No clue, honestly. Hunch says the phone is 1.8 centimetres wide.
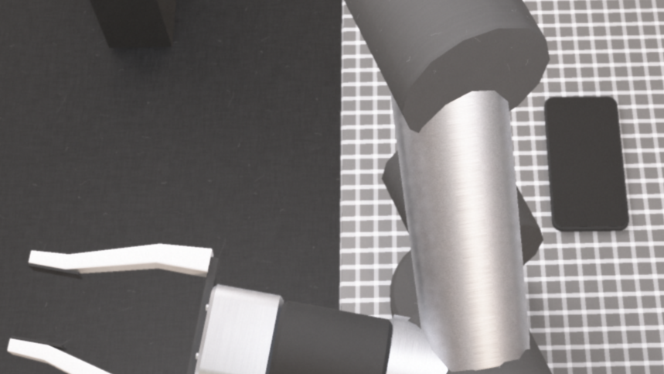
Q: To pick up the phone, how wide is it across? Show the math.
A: Distance from the camera ≈ 115.3 cm
Edge pixels: (548, 166), (622, 161)
Size in pixels = √((622 - 548)² + (166 - 161)²) = 74 px
Focal length ≈ 1140 px
Actual size = distance from the camera × size in pixels / focal length = 115.3 × 74 / 1140 = 7.5 cm
